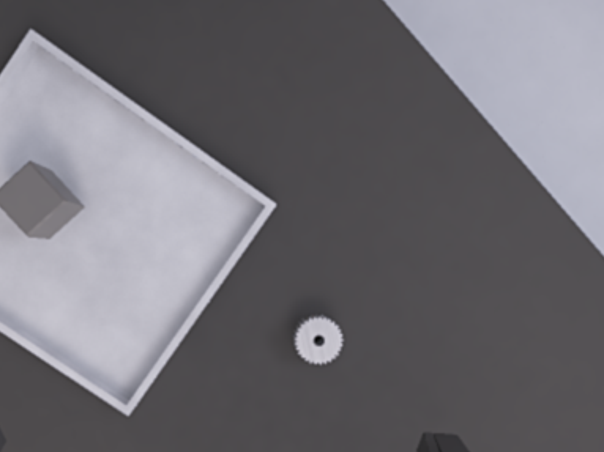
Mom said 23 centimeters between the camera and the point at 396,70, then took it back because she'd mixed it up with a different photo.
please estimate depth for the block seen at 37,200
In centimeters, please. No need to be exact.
26 centimeters
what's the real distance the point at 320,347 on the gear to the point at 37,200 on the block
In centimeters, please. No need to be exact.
21 centimeters
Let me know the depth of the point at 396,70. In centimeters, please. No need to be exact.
34 centimeters
